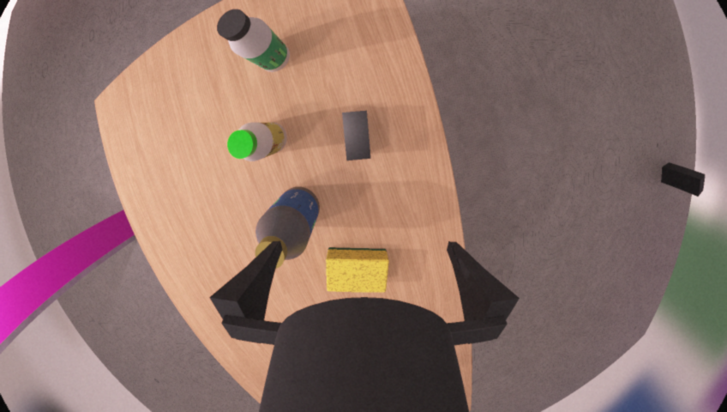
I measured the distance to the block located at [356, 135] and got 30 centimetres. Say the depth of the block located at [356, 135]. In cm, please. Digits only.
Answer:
30
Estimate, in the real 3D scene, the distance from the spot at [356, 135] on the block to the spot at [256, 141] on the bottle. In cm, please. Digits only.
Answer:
11.8
